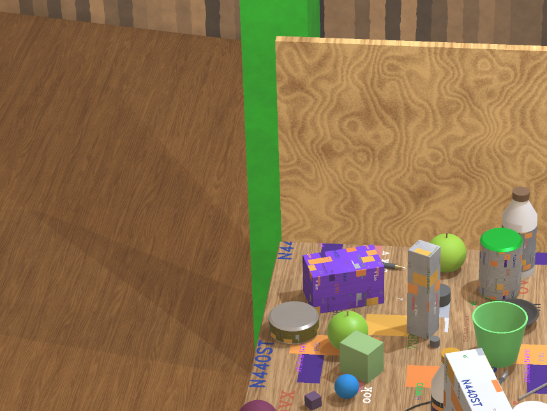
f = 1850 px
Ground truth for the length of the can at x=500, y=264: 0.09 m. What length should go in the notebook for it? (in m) 0.09 m.
